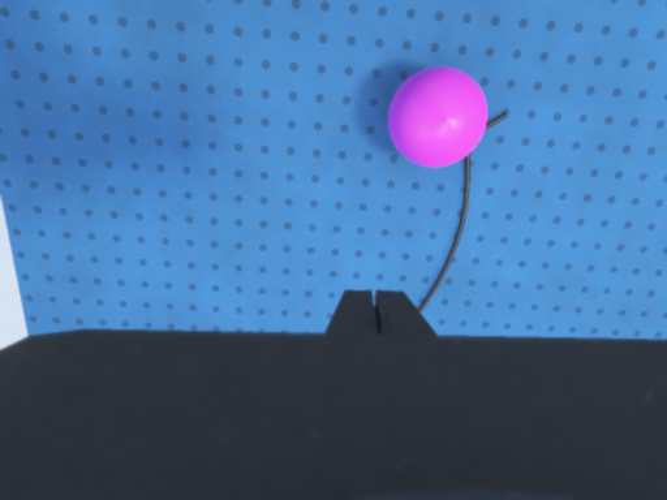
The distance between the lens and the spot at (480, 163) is 302mm.
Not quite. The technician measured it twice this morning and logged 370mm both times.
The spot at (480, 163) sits 370mm from the camera.
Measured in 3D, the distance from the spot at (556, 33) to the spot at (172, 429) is 401mm.
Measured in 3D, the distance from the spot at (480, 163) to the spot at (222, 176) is 230mm.
